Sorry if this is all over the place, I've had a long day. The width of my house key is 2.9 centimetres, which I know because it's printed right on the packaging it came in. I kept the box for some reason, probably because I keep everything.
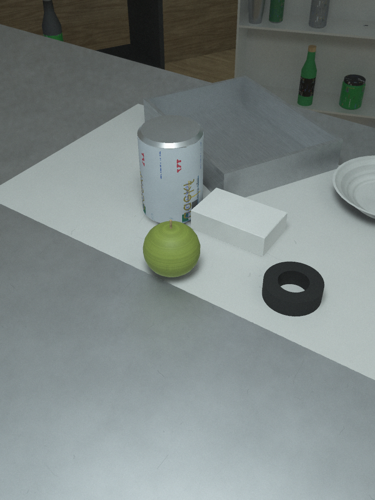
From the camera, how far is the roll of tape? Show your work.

Physical size: about 5.9 cm
Edges: (262, 283), (322, 294)
Size in pixels = sqrt((322 - 262)^2 + (294 - 283)^2) = 61 px
Focal length: about 550 px
Distance = focal length * physical size / size in pixels = 550 * 5.9 / 61 = 53.2 cm
